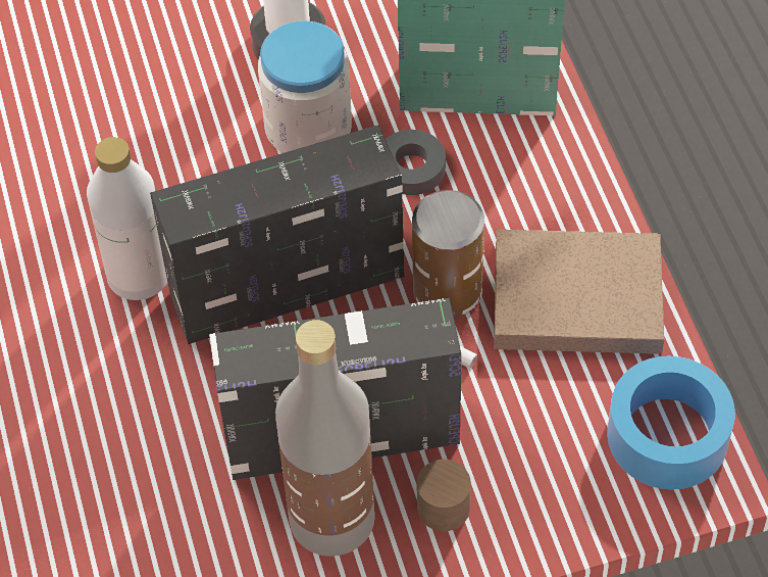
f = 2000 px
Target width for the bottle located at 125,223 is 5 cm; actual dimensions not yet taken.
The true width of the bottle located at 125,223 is 6 cm.
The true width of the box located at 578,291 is 16 cm.
